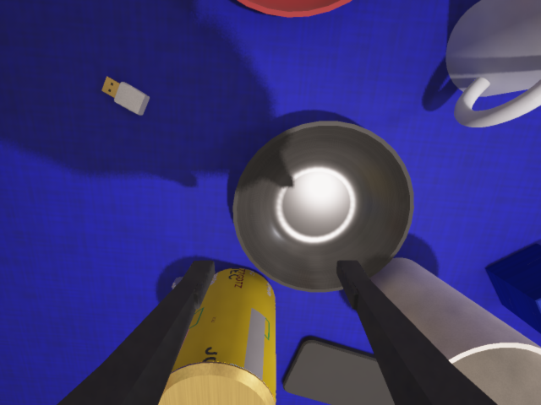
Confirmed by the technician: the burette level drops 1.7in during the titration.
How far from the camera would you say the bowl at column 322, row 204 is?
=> 9in
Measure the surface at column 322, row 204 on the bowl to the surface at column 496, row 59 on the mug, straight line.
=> 6in
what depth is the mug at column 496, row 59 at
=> 6in
